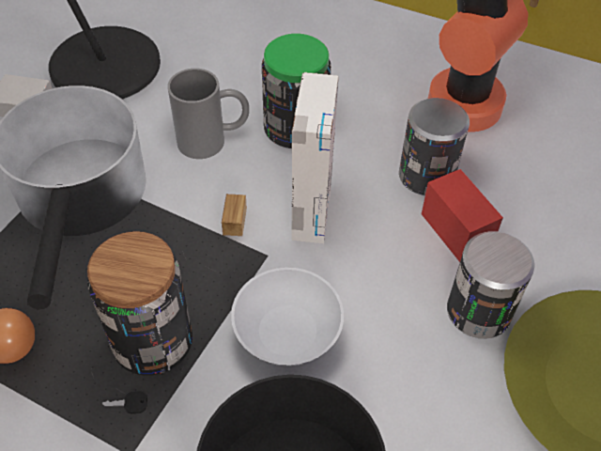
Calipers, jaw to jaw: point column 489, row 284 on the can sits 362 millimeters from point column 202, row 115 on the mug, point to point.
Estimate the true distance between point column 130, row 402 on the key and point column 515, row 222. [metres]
0.447 metres
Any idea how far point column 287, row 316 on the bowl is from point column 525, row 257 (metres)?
0.234 metres
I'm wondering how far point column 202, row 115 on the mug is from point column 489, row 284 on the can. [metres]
0.362 metres
